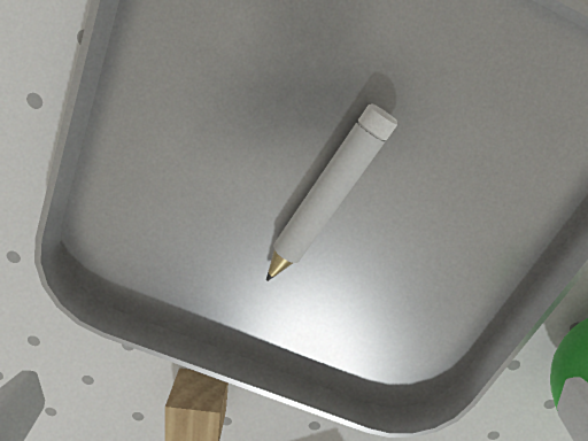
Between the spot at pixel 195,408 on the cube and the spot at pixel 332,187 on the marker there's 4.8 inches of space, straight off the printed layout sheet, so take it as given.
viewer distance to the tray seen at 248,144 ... 7.4 inches
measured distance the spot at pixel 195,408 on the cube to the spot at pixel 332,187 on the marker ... 4.8 inches
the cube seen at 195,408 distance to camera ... 8.5 inches
